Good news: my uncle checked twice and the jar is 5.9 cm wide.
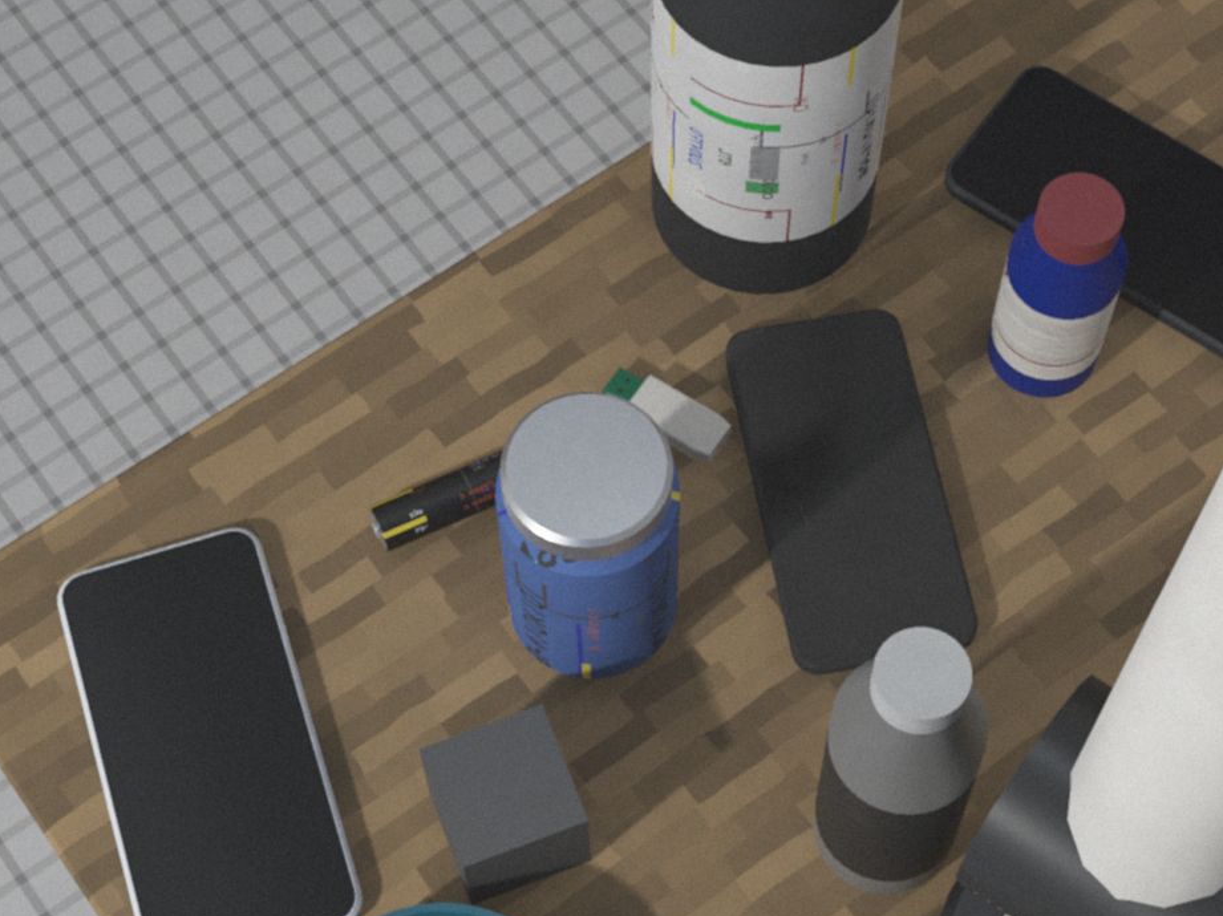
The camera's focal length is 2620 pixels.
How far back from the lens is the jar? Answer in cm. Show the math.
True size ≈ 5.9 cm (from the question)
Edges: (501, 534), (677, 534)
Size in pixels = 677 − 501 = 176 px
Depth = focal length × true size ÷ size in pixels = 2620 × 5.9 ÷ 176 = 87.8 cm
